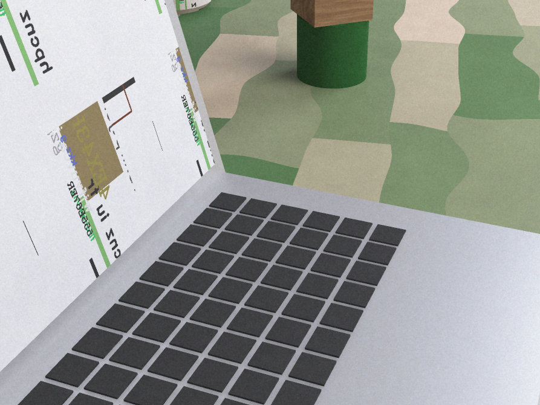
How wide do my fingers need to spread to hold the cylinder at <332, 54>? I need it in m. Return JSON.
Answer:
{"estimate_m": 0.055}
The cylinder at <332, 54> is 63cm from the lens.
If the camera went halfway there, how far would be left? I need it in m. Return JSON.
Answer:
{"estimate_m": 0.315}
